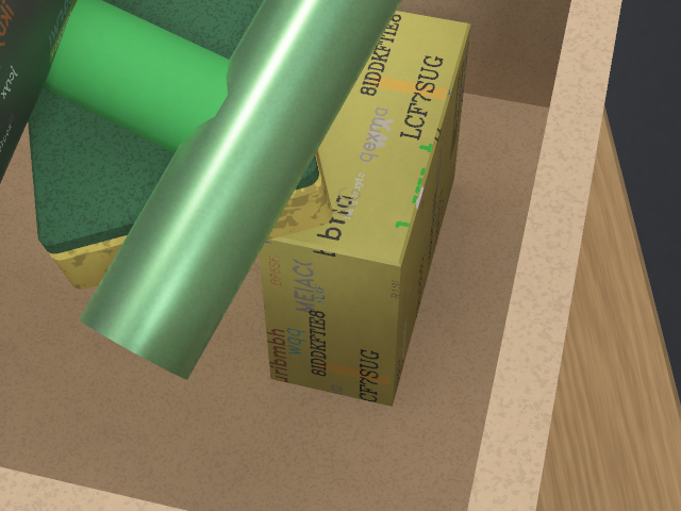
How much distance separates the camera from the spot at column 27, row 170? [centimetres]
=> 41.3 cm
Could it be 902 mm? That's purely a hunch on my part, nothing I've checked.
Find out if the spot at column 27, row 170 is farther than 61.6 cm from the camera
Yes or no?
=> no
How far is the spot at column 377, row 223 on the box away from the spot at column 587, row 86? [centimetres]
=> 11.3 cm
